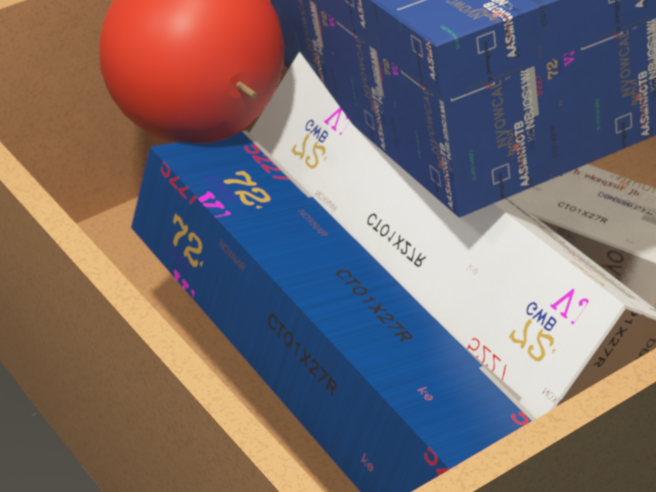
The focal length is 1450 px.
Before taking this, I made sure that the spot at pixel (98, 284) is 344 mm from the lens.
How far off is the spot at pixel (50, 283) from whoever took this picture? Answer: The distance between the lens and the spot at pixel (50, 283) is 374 mm.
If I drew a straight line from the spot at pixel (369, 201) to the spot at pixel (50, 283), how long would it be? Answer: From the spot at pixel (369, 201) to the spot at pixel (50, 283) it is 100 mm.
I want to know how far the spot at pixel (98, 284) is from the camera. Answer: Relative to the camera, the spot at pixel (98, 284) sits at a depth of 344 mm.
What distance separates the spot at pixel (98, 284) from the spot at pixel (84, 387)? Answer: The spot at pixel (98, 284) and the spot at pixel (84, 387) are 53 mm apart.
